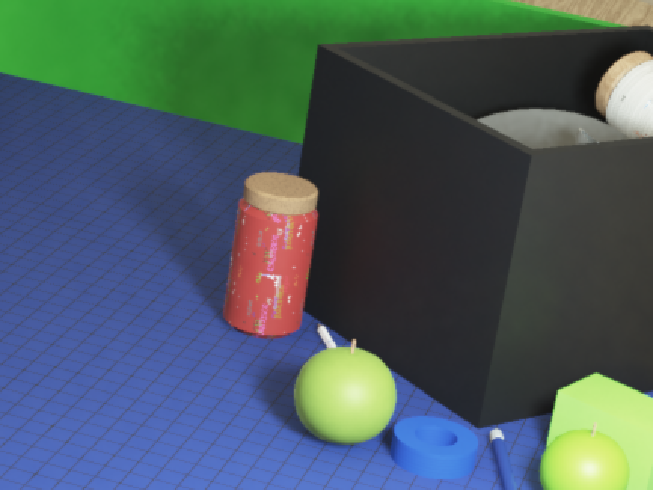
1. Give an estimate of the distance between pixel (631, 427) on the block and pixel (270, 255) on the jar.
roughly 0.32 m
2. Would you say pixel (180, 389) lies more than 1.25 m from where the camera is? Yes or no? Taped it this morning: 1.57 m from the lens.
yes
